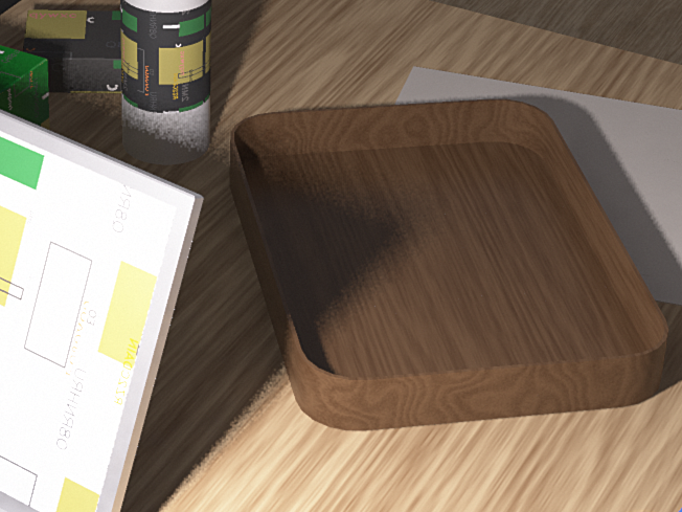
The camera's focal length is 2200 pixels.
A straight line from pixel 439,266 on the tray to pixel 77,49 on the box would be 1.1 ft long.
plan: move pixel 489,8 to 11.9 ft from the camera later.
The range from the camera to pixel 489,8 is 12.5 ft.
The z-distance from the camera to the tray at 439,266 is 4.6 ft.
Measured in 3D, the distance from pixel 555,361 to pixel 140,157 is 1.2 ft.
